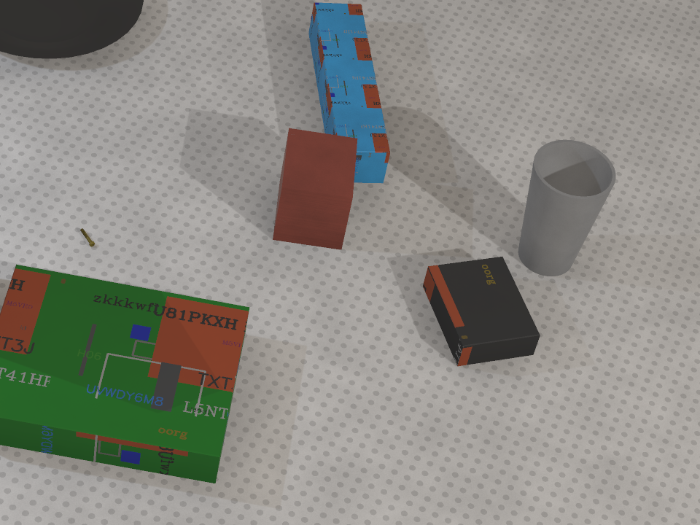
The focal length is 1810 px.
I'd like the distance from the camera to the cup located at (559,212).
It's 152 cm away.
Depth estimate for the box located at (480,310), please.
The camera is 151 cm from the box located at (480,310).
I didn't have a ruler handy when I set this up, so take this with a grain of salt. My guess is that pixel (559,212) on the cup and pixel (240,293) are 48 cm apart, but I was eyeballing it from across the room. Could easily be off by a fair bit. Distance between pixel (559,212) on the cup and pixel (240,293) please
The distance is about 28 cm.
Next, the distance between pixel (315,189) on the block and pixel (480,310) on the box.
17 cm
